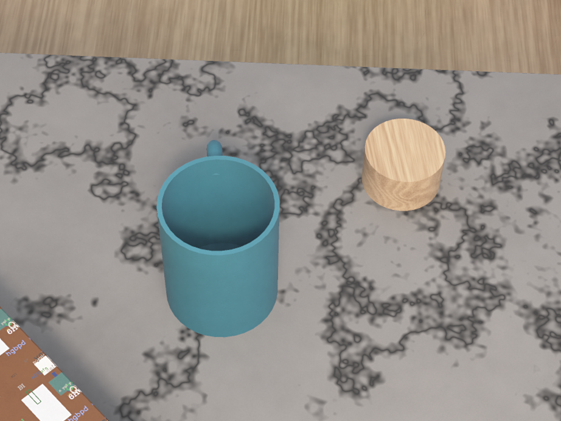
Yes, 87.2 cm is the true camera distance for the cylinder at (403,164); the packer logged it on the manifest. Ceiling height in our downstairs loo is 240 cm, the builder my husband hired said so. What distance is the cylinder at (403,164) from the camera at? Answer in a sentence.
That's given as 87.2 cm.
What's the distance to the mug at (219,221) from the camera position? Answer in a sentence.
The depth is 84.7 cm.
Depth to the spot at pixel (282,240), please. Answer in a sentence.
It's 87.5 cm away.
